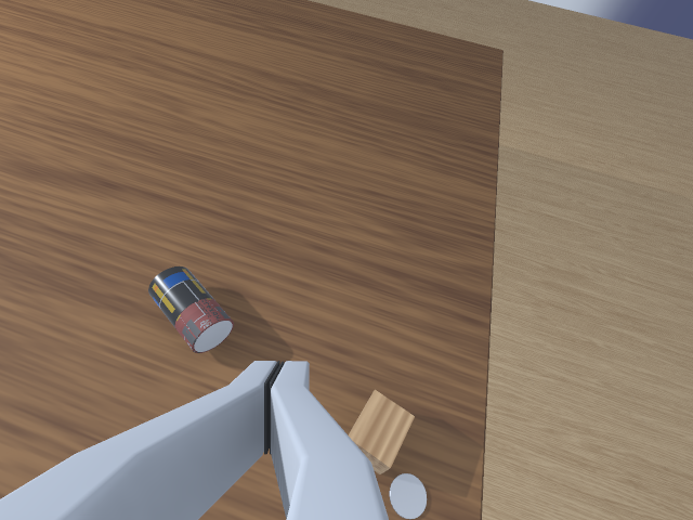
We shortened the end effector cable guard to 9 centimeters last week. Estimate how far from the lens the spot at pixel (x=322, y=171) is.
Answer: approximately 40.1 centimeters
